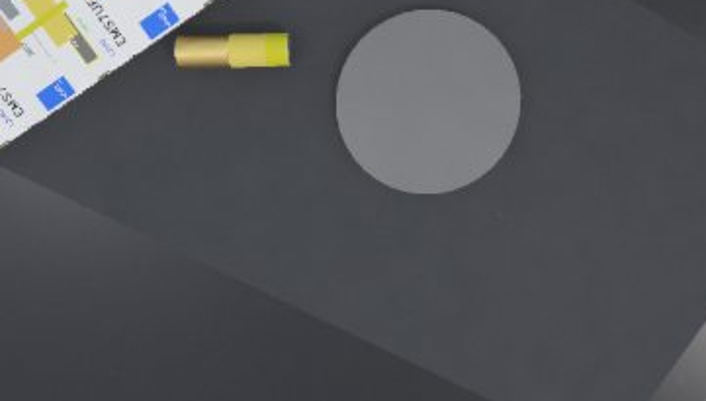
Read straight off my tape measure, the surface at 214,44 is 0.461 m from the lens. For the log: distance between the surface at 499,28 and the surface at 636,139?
approximately 0.1 m

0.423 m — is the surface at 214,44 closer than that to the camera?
no

